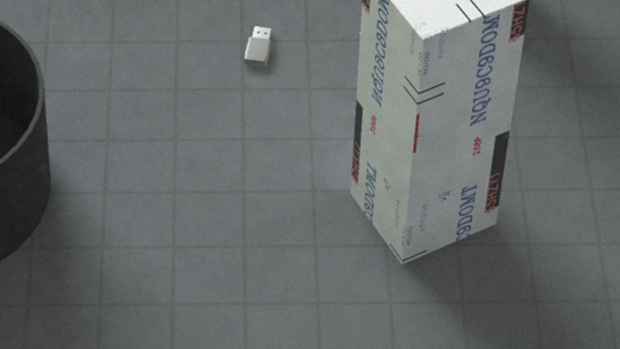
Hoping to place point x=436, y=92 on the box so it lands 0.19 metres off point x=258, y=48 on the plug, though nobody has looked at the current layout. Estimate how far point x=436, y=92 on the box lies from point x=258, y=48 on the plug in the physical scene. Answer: approx. 0.26 metres
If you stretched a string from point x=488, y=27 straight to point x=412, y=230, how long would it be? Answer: approx. 0.17 metres
